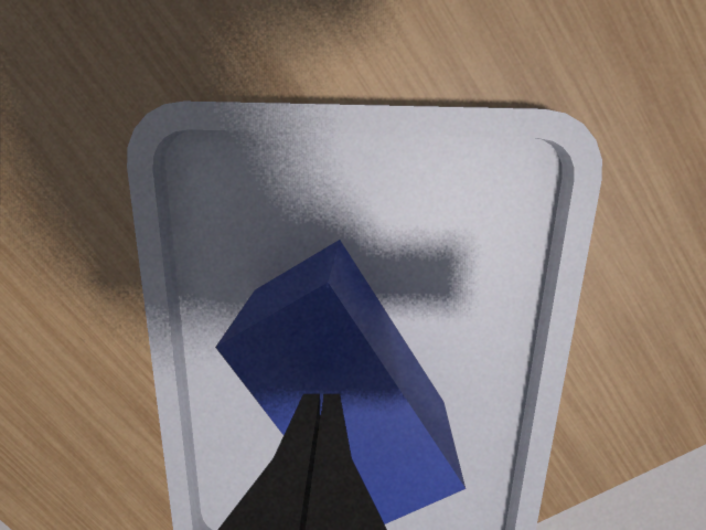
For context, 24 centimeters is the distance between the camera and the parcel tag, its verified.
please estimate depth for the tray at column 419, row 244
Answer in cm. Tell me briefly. 14.1 centimeters from the camera.
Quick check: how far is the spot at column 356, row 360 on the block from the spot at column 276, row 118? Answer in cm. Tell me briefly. 6.8 centimeters or so.
